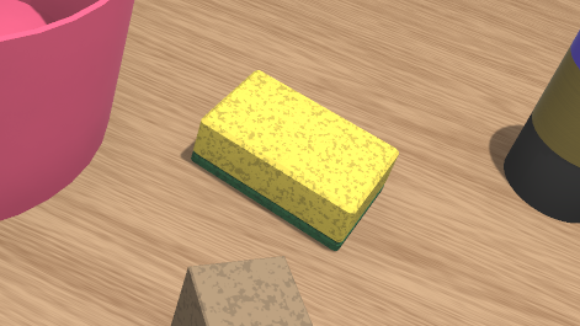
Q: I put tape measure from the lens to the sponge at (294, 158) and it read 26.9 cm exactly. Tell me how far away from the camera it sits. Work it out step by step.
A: Depth = 26.9 cm (given)
Answer: 26.9 cm
